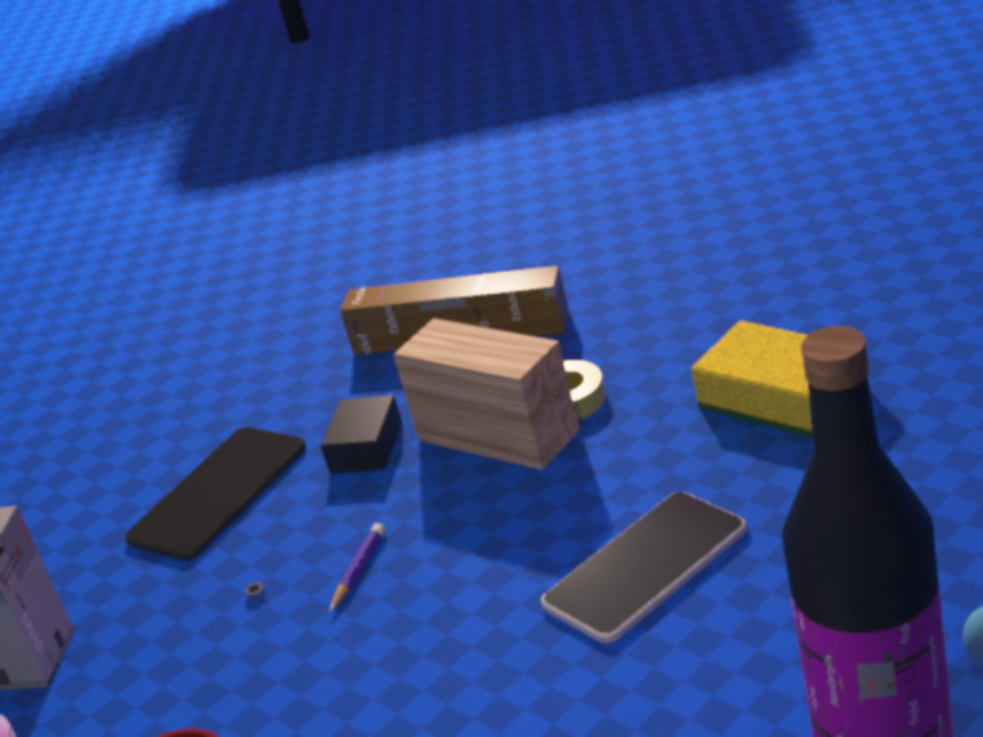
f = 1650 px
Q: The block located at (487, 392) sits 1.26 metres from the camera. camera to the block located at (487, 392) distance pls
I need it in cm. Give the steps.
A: Depth ≈ 126.0 cm (as stated)
Answer: 126.0 cm
